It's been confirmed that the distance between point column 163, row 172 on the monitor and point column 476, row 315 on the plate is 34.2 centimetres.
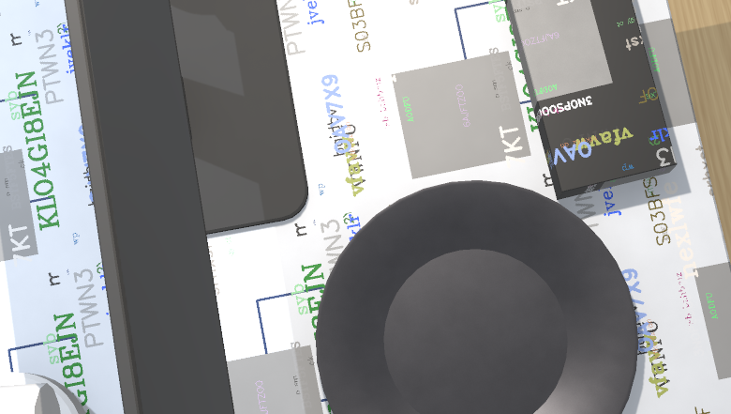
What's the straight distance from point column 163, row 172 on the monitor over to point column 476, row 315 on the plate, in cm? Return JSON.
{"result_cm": 34.2}
